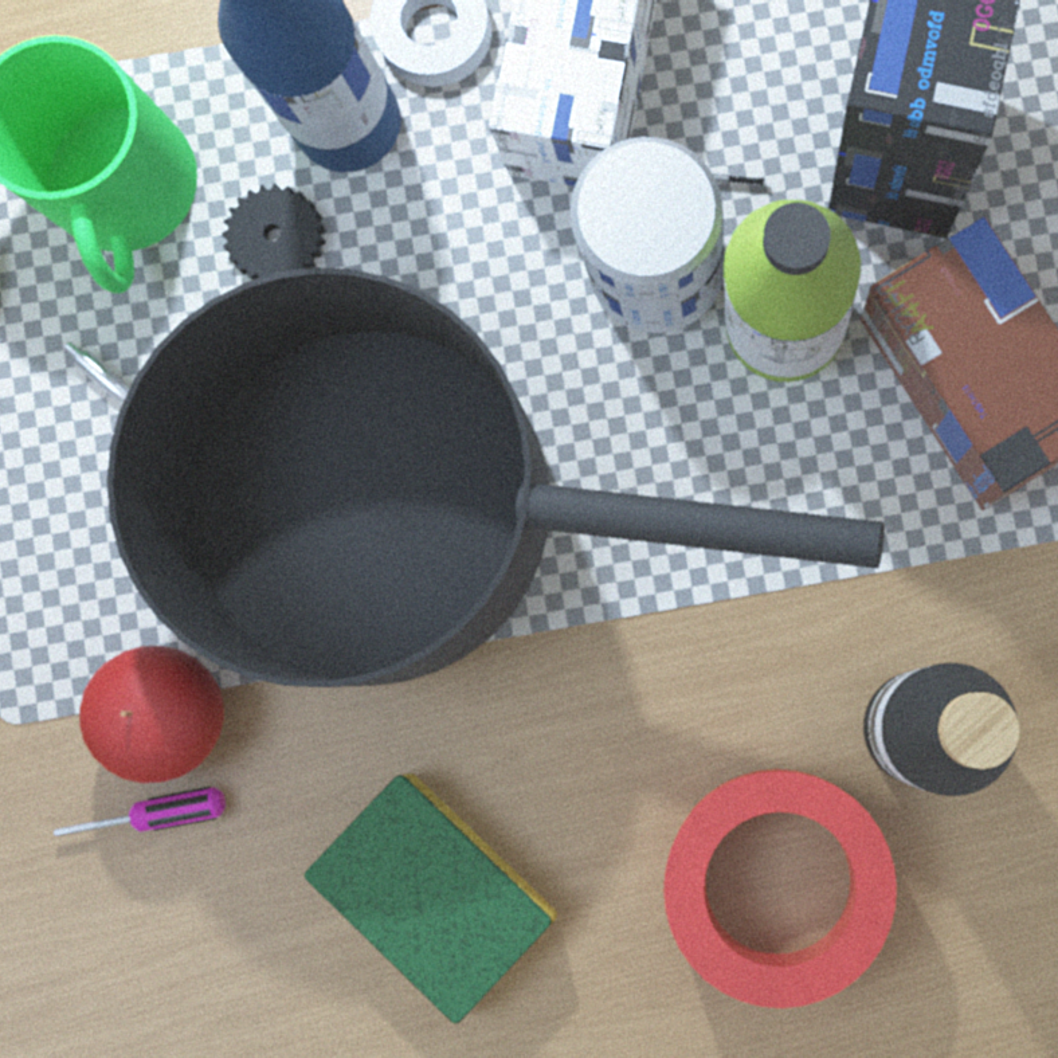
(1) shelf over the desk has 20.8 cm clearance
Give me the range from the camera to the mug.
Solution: 94 cm
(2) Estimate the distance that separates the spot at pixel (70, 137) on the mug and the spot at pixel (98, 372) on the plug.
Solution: 13.5 cm
